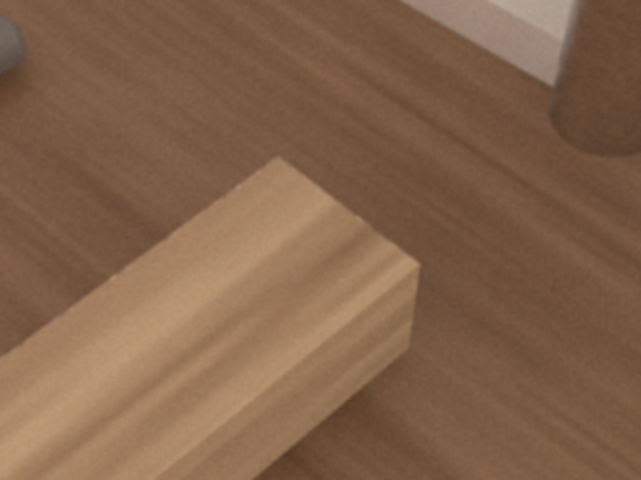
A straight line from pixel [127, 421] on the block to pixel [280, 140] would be 7.4 cm long.
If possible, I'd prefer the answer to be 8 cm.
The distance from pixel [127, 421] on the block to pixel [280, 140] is 7.4 cm.
